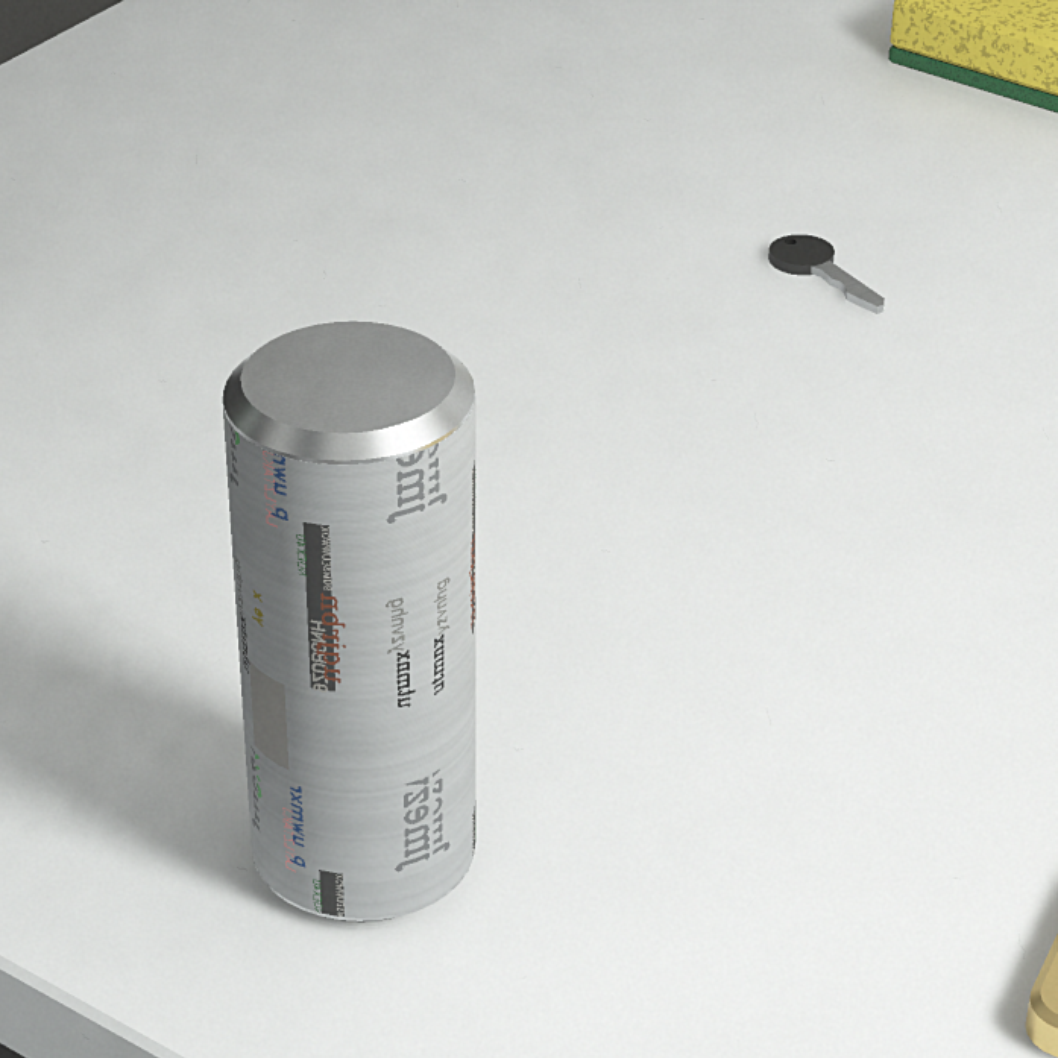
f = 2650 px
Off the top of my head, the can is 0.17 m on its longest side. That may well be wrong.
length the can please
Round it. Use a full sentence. The overall length of the can works out to 0.14 m.
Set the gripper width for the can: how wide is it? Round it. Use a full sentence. In reality, the can is 0.05 m wide.
